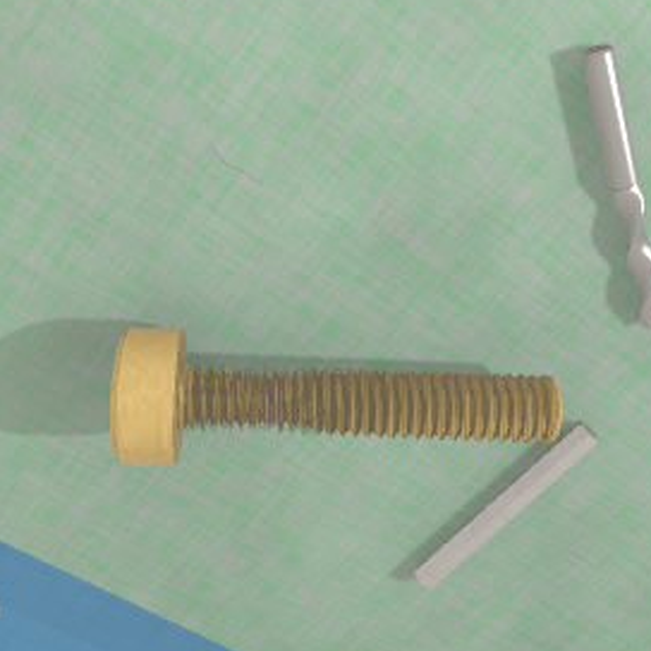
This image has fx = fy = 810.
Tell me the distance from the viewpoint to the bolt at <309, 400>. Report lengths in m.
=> 0.18
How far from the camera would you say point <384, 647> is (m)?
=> 0.244
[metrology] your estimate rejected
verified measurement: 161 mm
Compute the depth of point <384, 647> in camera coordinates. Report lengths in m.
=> 0.161
